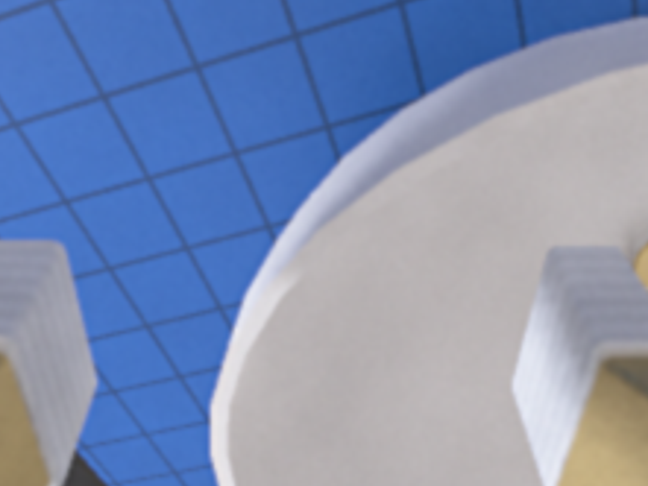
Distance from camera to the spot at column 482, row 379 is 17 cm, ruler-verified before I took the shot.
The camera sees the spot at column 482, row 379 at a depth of 17 cm.
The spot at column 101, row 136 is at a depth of 13 cm.
